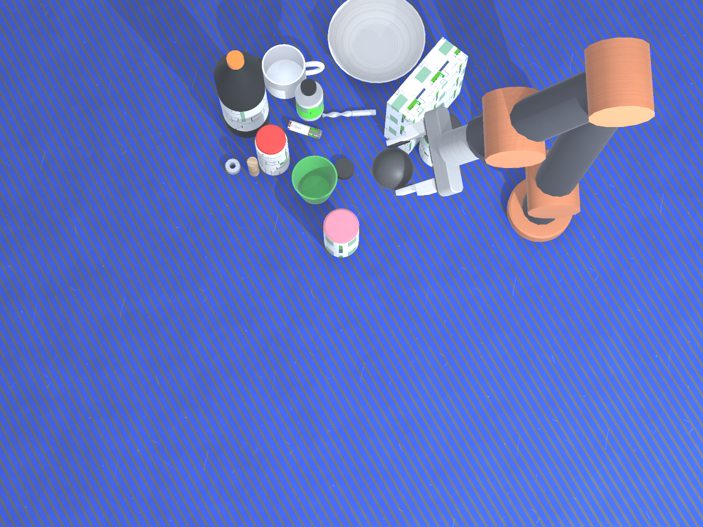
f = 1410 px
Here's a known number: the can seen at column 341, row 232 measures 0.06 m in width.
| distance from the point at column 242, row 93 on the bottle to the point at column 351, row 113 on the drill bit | 0.29 m |
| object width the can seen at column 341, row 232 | 0.06 m |
